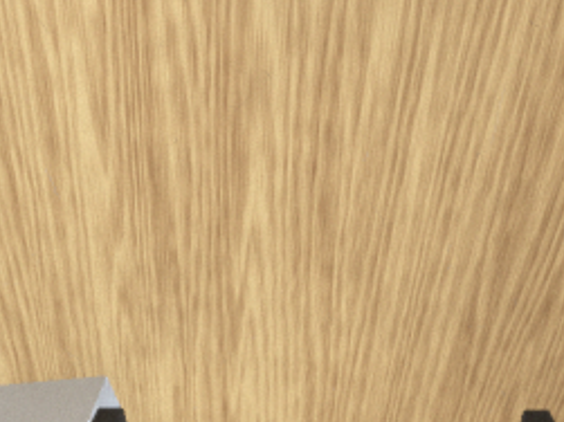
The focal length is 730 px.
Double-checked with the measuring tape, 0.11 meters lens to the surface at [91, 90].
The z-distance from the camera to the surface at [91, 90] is 0.11 meters.
